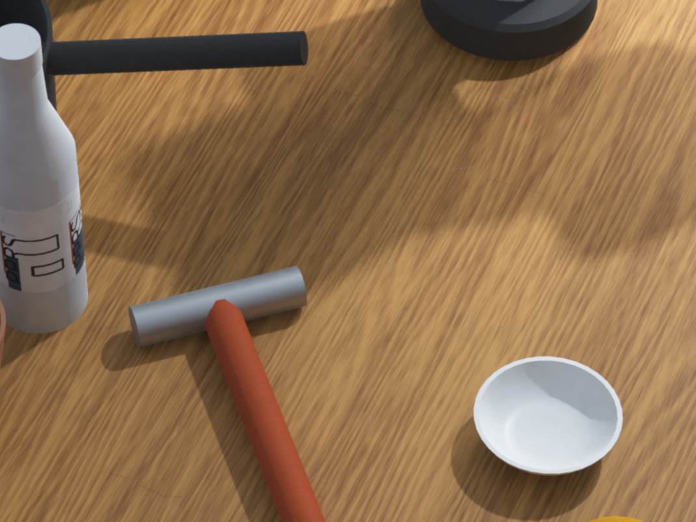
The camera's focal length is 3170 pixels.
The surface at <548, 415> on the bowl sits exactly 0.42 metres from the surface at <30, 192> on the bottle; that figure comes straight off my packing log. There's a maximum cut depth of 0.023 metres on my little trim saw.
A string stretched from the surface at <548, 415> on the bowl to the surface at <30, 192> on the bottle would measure 0.42 metres.
